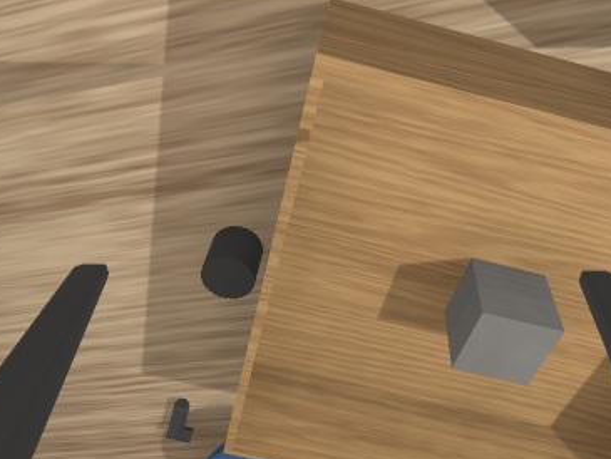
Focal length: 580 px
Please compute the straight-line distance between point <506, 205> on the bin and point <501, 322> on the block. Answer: The Euclidean distance from point <506, 205> on the bin to point <501, 322> on the block measures 53 millimetres.
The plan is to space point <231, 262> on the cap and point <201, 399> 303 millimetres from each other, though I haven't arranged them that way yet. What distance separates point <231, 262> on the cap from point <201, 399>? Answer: Straight-line distance, point <231, 262> on the cap to point <201, 399>: 144 millimetres.
